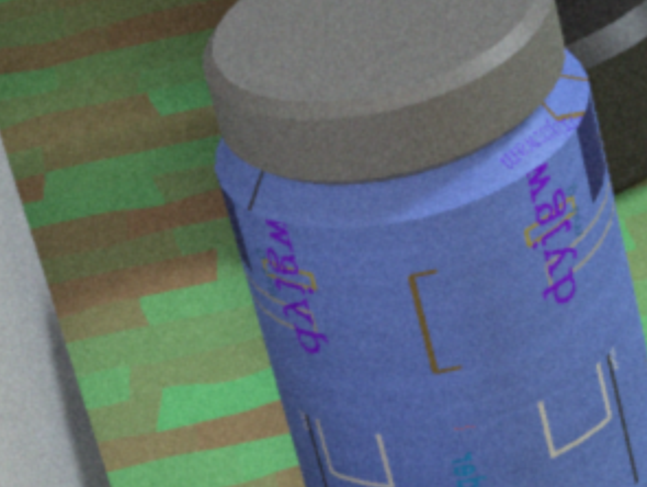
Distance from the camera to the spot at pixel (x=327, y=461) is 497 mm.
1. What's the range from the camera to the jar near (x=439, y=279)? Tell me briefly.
473 mm.
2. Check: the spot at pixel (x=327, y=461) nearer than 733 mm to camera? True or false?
true
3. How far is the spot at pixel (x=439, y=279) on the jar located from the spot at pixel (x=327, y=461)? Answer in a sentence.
I get 36 mm.
